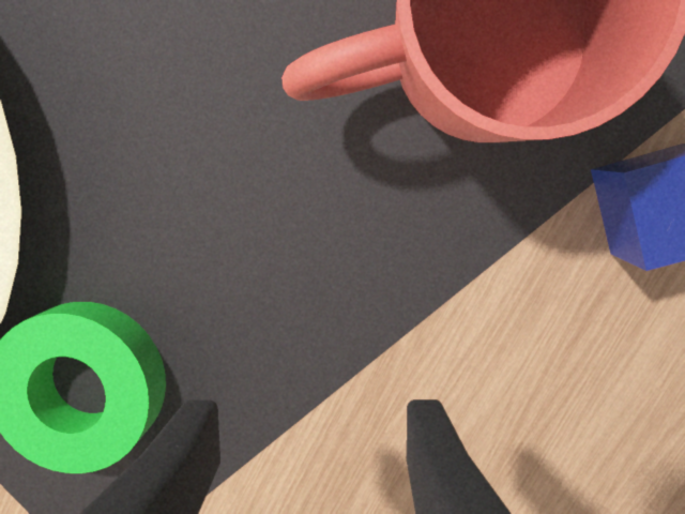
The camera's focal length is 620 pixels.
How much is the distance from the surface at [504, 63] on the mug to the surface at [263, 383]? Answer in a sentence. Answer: The 3D distance between the surface at [504, 63] on the mug and the surface at [263, 383] comes to 15.6 cm.
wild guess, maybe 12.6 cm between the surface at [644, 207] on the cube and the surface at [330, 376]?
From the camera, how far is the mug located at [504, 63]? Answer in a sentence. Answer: The mug located at [504, 63] sits 22.3 cm from the camera.
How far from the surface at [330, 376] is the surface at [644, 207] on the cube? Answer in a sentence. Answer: The distance from the surface at [644, 207] on the cube to the surface at [330, 376] is 13.2 cm.
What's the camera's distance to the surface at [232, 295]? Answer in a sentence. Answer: The surface at [232, 295] sits 24.9 cm from the camera.
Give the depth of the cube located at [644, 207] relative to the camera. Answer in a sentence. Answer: The distance from the camera to the cube located at [644, 207] is 19.9 cm.
